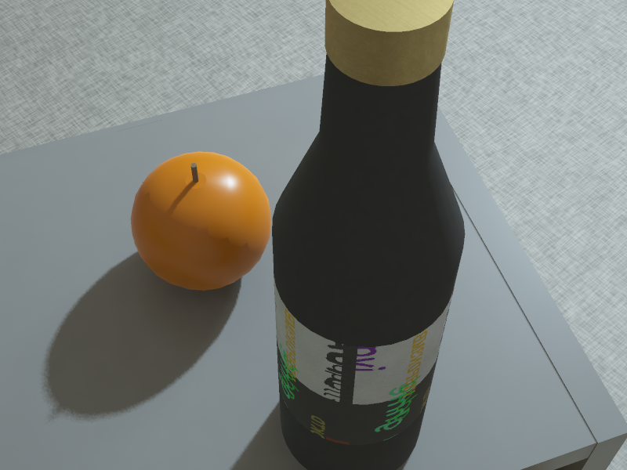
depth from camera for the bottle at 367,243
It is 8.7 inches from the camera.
8.7 inches.
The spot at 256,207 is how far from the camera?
13.6 inches.
